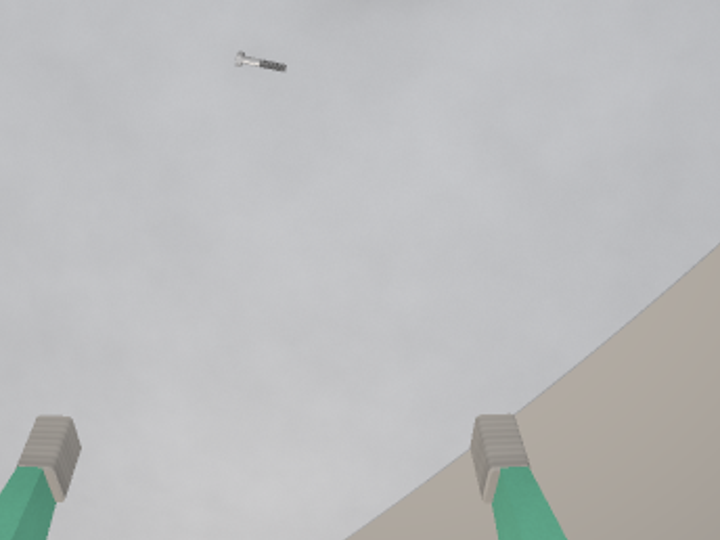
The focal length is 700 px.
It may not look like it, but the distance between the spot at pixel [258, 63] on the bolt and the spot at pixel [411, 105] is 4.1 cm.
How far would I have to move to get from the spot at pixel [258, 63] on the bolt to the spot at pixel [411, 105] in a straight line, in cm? 4.1 cm.
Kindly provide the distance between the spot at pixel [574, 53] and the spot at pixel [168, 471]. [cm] 18.2 cm.
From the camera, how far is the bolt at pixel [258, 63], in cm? 17.4 cm.
